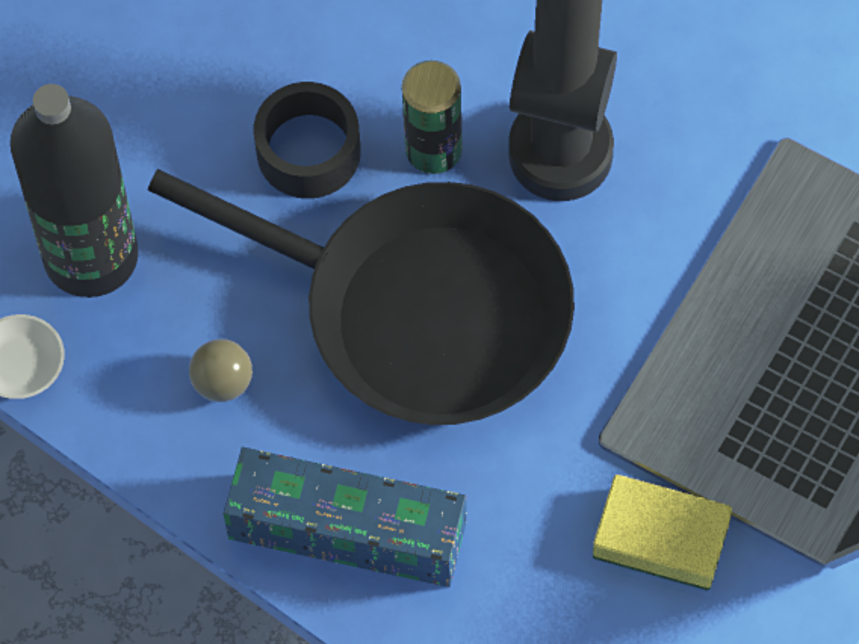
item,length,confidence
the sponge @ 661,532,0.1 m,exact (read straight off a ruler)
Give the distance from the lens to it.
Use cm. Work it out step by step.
Real span ≈ 10.0 cm (as stated)
Opposite edges: (602, 515), (720, 548)
Span in pixels = √((720 − 602)² + (548 − 515)²) = 123 px
Focal length ≈ 3600 px
Depth = focal length × real span / span in pixels = 3600 × 10.0 / 123 = 292.7 cm
